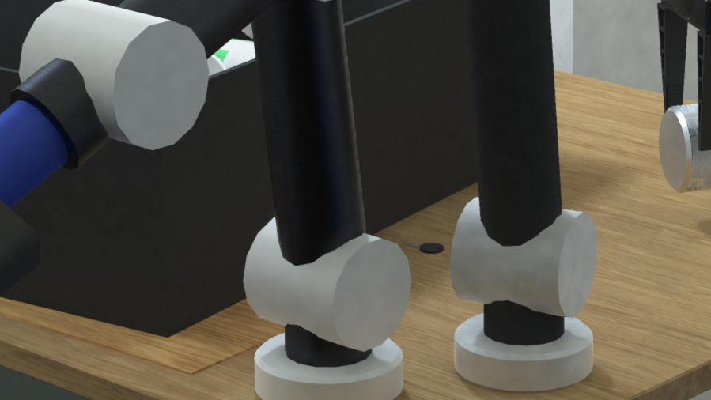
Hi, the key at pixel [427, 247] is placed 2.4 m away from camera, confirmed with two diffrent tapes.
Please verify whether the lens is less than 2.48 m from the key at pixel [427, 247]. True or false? True.
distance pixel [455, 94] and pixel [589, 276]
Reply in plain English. It comes to 0.44 m.
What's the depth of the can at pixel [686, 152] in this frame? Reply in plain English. The camera is 2.4 m from the can at pixel [686, 152].
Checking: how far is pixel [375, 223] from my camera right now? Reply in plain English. It's 2.44 m away.
